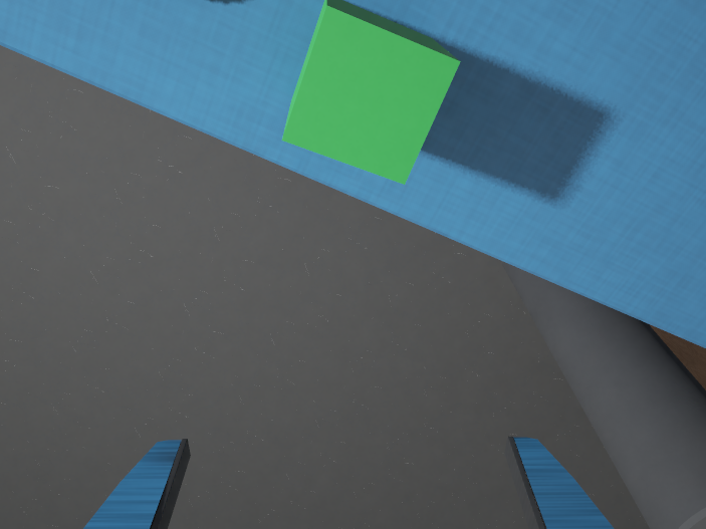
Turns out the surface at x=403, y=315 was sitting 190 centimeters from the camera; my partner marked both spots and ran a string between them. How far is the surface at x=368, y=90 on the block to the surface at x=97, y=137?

153 centimeters.

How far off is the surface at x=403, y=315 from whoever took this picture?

190 centimeters.

